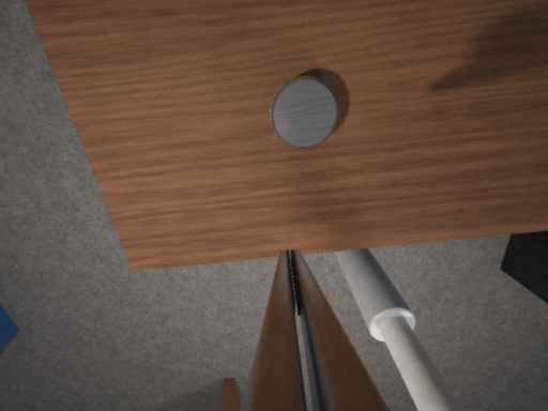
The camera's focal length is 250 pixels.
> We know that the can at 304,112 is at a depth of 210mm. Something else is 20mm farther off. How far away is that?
Going by the figure you gave, it's 230mm.
